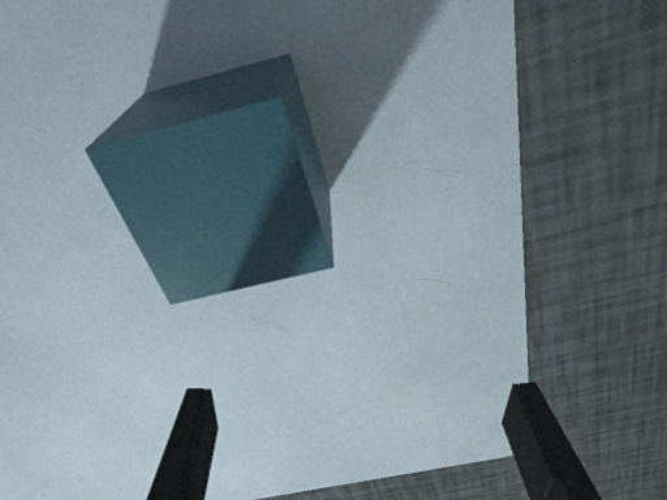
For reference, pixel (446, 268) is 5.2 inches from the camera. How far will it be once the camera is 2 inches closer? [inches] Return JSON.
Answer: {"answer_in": 3.2}
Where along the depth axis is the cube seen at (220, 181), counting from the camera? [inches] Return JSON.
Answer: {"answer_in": 3.2}
